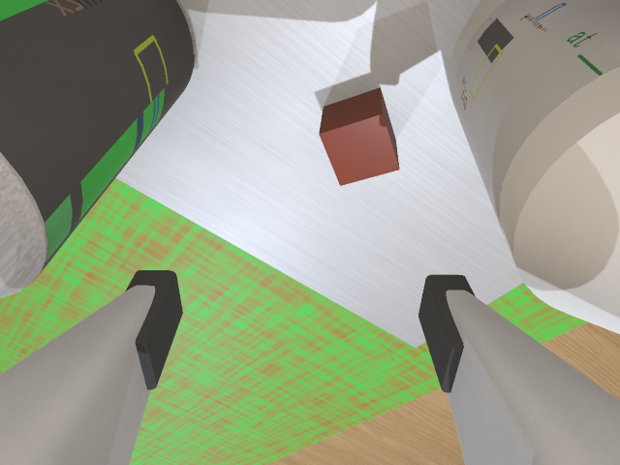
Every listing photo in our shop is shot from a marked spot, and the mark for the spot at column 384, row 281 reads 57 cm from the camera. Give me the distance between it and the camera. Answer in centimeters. 57 cm, as you mentioned.
